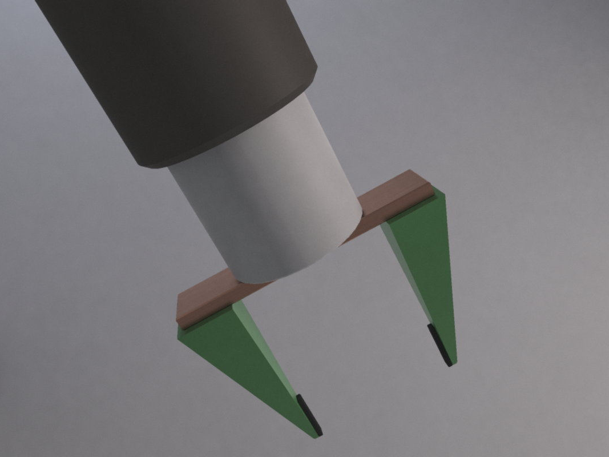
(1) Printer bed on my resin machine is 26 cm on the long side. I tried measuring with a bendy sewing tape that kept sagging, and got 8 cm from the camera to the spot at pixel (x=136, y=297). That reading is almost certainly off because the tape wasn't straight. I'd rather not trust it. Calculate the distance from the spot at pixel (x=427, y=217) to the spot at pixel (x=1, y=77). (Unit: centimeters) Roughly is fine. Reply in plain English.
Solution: The spot at pixel (x=427, y=217) and the spot at pixel (x=1, y=77) are 92 cm apart.
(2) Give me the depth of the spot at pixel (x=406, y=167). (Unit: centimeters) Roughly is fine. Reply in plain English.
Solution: The spot at pixel (x=406, y=167) sits 84 cm from the camera.
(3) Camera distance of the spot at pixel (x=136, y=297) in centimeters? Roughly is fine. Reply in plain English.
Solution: The camera is separated from the spot at pixel (x=136, y=297) by 70 cm.
